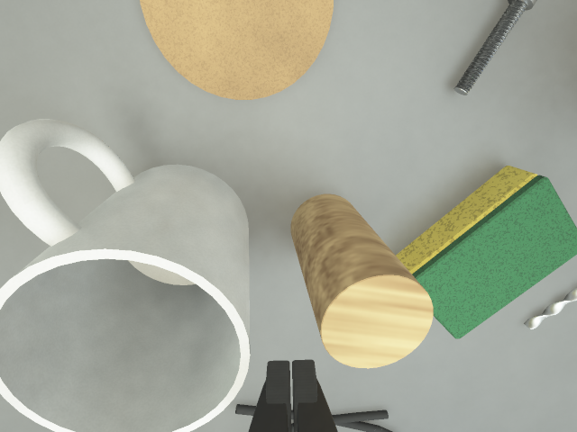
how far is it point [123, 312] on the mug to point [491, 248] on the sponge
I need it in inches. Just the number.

8

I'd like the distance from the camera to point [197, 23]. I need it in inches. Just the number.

5.9

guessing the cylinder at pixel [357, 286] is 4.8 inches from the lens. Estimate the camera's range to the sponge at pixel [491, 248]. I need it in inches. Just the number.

7.4

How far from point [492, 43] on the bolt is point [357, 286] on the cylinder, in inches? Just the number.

5.8

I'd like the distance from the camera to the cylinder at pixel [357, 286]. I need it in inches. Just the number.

4.4

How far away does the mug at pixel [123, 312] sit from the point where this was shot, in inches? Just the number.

6.4

